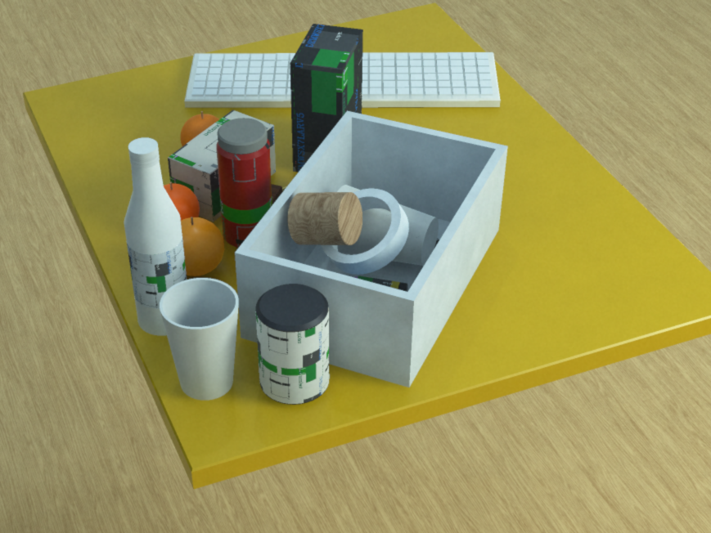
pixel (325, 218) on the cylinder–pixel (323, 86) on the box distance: 0.26 m
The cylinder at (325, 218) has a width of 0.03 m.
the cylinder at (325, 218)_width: 0.03 m
